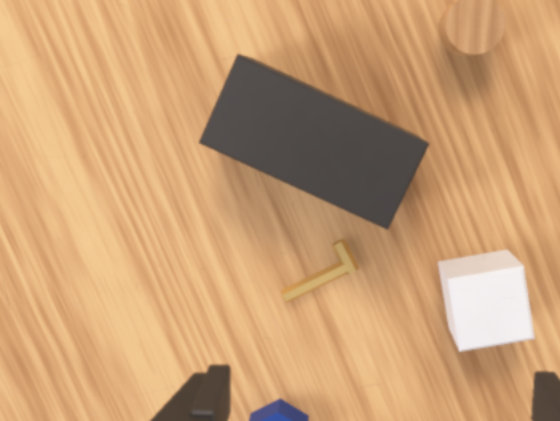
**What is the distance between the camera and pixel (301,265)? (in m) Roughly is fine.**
0.31 m.

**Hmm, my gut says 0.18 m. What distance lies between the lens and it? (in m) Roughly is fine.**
0.31 m.

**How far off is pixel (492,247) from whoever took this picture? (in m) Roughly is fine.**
0.3 m.

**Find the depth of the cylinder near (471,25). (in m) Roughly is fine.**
0.26 m.

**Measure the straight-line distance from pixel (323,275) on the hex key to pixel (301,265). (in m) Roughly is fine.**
0.01 m.

